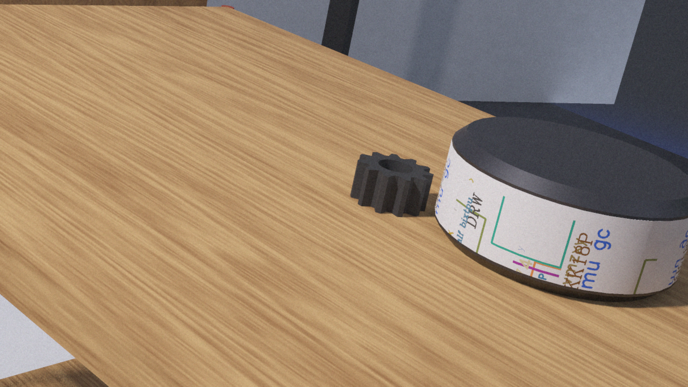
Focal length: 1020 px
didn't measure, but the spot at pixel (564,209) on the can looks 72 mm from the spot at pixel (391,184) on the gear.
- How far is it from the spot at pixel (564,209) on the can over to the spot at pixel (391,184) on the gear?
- Just about 69 mm.
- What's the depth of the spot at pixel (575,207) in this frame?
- Depth: 304 mm.
